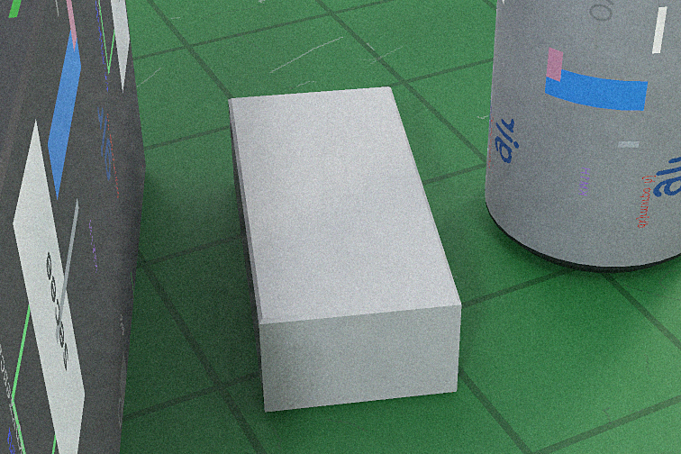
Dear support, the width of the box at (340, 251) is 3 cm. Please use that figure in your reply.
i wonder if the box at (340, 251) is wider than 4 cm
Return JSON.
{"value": false}
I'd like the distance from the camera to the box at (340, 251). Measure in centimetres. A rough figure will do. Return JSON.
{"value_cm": 20}
